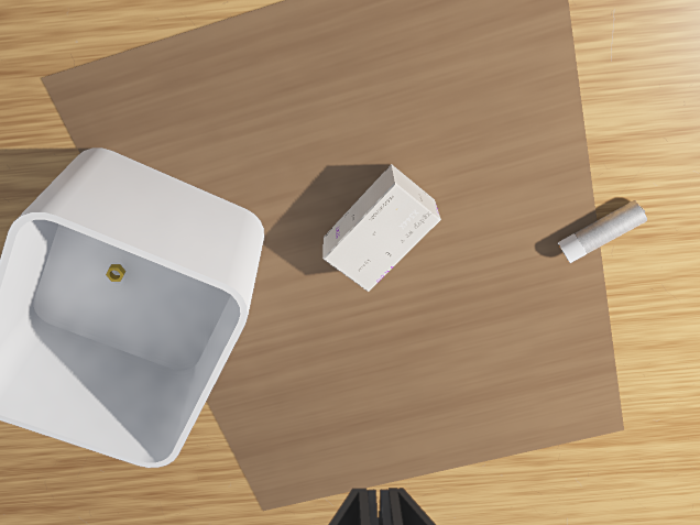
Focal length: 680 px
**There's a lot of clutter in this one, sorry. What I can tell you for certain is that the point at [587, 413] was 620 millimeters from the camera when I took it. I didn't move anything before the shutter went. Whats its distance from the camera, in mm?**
620 millimeters.

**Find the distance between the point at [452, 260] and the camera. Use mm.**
About 541 millimeters.

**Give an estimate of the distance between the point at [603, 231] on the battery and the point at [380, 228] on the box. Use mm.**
About 171 millimeters.

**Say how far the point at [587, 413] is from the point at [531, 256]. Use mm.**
About 178 millimeters.

